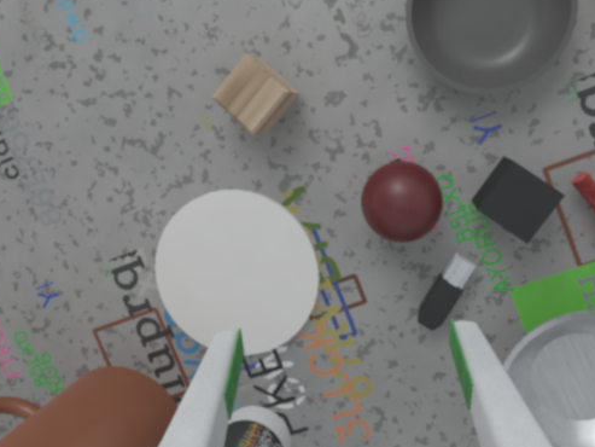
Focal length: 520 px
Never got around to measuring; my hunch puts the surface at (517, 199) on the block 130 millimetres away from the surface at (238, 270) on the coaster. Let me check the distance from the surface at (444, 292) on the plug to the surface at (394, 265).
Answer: 33 millimetres
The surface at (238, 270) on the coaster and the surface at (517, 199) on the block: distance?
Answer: 163 millimetres
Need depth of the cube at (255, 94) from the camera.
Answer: 266 millimetres
